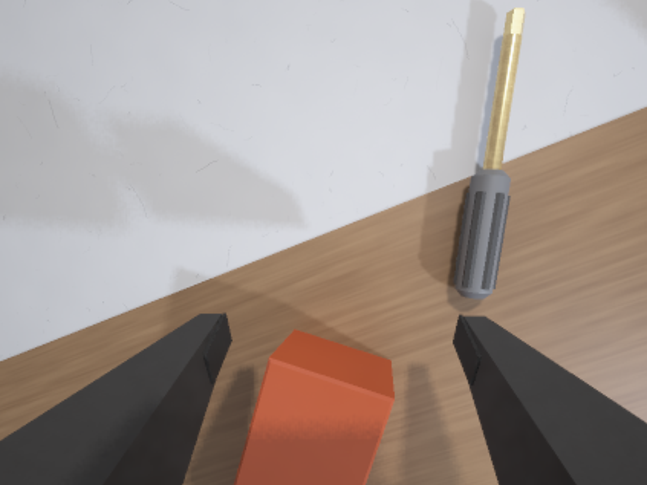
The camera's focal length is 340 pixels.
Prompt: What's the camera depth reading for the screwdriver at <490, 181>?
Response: 0.142m

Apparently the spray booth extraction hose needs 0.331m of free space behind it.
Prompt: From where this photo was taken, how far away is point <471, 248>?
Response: 0.144m

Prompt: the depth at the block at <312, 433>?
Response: 0.127m

